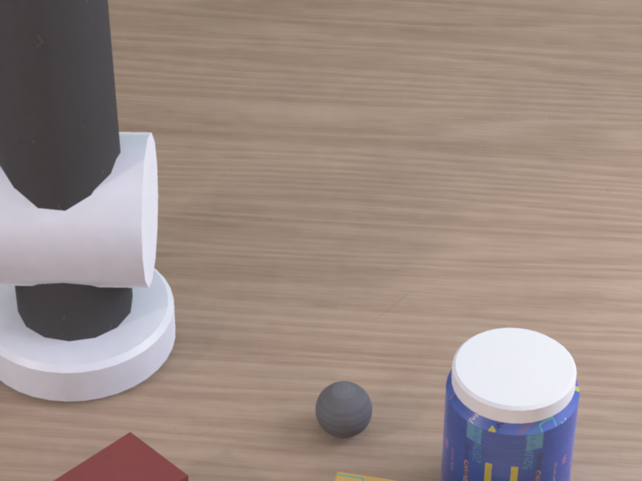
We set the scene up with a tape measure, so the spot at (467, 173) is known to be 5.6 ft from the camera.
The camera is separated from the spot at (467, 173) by 5.6 ft.
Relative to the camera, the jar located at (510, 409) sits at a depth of 4.2 ft.
